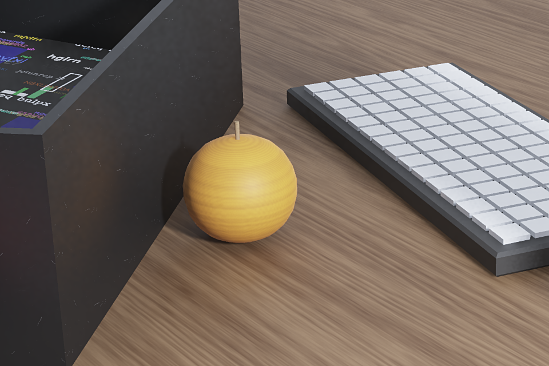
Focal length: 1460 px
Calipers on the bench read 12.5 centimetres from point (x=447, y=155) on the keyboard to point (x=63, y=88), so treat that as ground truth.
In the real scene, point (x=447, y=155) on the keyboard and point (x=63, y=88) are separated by 12.5 centimetres, point to point.
